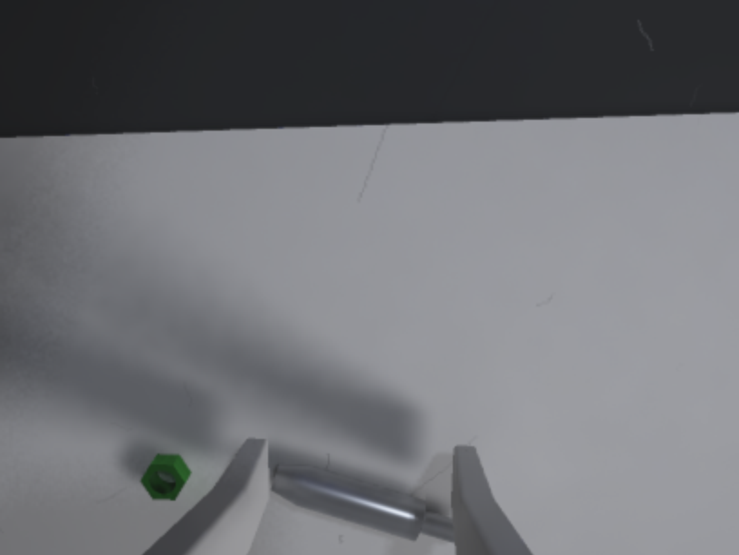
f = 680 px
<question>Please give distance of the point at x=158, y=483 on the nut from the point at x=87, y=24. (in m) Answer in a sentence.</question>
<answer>That's roughly 0.11 m.</answer>
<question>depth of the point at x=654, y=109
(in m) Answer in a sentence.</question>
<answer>The point at x=654, y=109 sits about 0.14 m away.</answer>
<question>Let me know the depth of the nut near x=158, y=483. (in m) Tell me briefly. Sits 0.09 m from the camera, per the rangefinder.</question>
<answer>Depth: 0.09 m.</answer>
